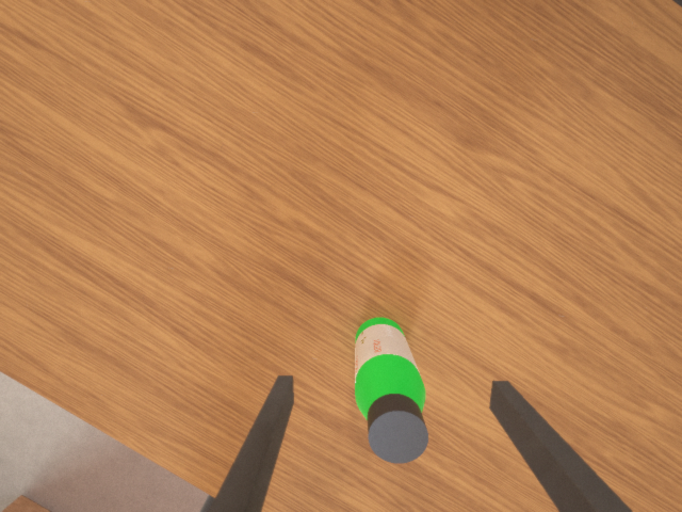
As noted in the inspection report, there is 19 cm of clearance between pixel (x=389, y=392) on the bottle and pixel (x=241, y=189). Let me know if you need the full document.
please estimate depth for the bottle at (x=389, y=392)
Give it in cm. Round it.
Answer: The camera is 15 cm from the bottle at (x=389, y=392).
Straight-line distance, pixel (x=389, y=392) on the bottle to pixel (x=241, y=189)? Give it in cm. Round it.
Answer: It comes to 19 cm.
